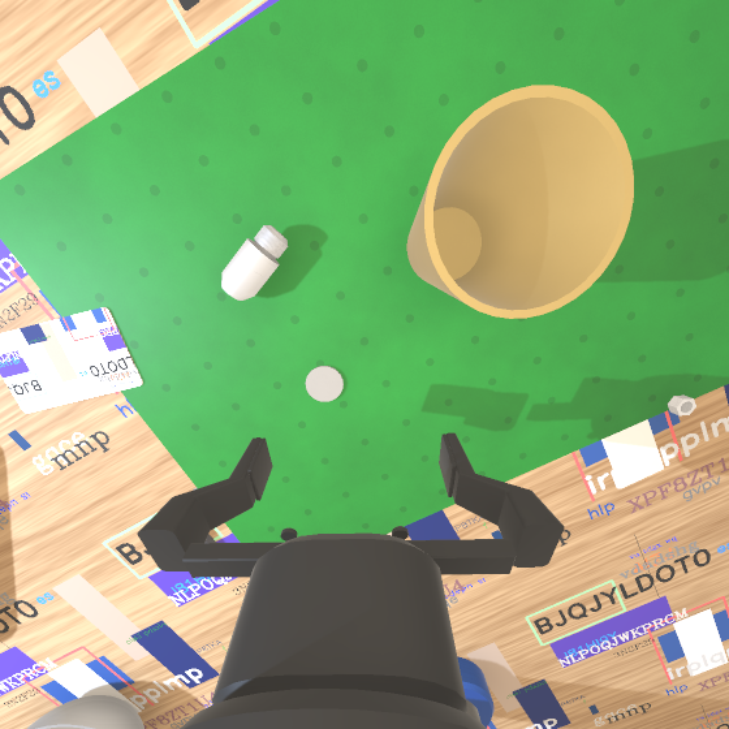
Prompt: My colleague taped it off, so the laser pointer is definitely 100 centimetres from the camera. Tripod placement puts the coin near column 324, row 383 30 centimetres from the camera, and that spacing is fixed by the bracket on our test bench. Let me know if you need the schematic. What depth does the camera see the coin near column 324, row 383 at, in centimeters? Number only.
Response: 30

